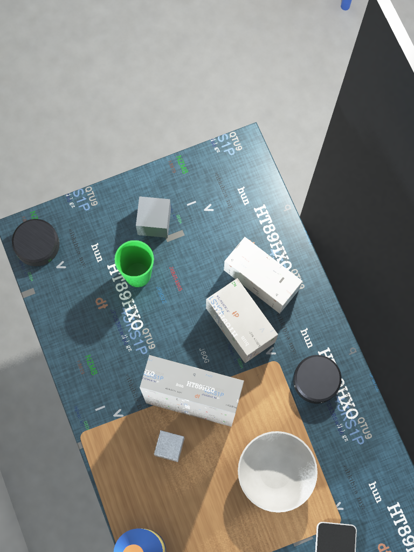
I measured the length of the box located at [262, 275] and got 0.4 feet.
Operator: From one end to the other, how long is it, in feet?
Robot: 0.4 feet
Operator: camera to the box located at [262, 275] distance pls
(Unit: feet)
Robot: Roughly 5.1 feet
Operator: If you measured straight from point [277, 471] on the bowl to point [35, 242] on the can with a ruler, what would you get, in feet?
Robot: Roughly 1.8 feet
